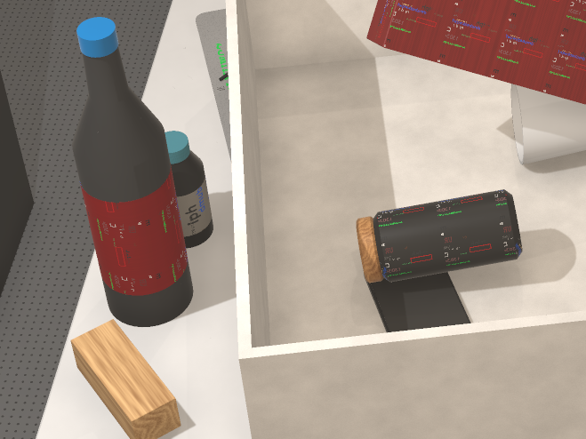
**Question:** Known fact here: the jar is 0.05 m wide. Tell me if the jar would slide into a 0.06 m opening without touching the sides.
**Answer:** yep

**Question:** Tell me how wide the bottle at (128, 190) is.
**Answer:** approximately 0.06 m

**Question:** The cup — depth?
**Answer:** approximately 1.33 m

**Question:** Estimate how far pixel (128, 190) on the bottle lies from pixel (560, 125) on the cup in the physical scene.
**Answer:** approximately 0.34 m

